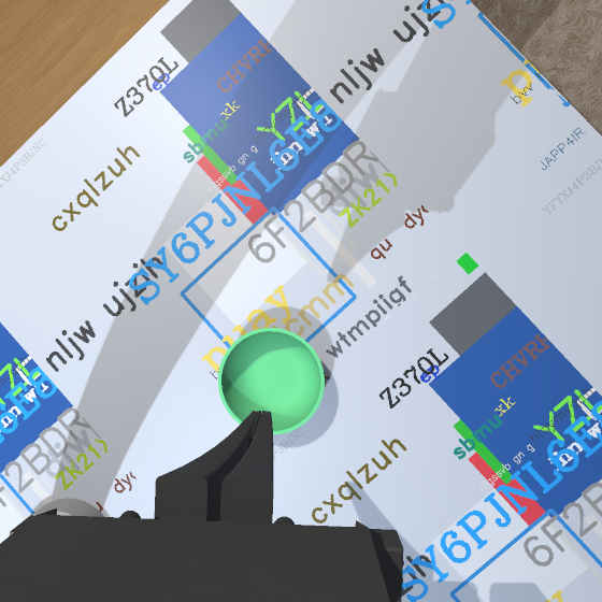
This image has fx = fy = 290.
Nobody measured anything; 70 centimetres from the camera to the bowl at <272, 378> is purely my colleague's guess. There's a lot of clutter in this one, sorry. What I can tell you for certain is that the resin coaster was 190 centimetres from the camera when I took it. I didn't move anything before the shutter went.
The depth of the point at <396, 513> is 26.9 centimetres.
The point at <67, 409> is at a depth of 28.3 centimetres.
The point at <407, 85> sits 26.7 centimetres from the camera.
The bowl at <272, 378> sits 27 centimetres from the camera.
